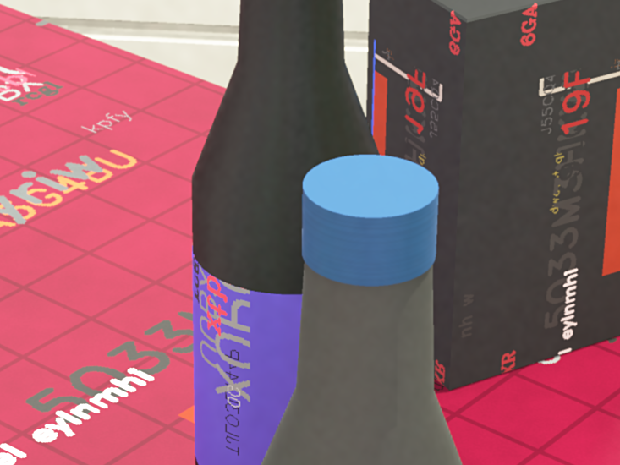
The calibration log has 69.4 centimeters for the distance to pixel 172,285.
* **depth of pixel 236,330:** 53.3 centimeters
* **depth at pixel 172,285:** 69.4 centimeters
